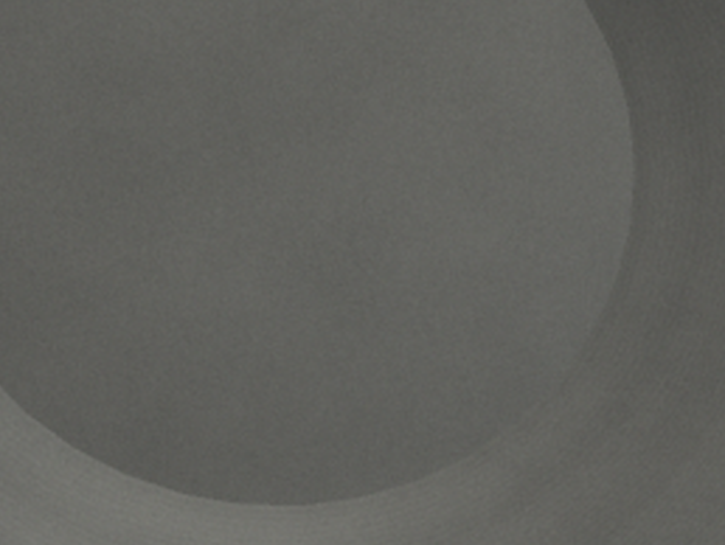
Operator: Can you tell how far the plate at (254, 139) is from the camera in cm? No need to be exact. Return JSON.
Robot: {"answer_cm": 21}
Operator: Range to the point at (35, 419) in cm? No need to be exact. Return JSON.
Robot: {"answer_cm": 23}
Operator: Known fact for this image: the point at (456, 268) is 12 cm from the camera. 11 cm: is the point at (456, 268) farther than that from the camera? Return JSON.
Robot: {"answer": true}
